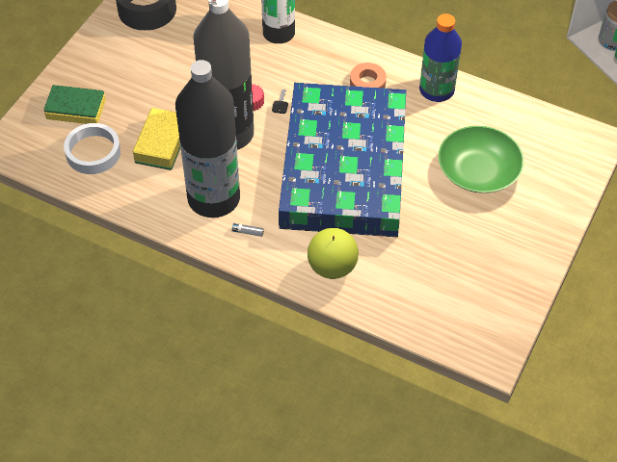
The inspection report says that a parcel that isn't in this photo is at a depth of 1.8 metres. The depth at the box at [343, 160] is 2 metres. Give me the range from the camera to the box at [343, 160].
2 metres

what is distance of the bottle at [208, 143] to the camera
1.84 metres

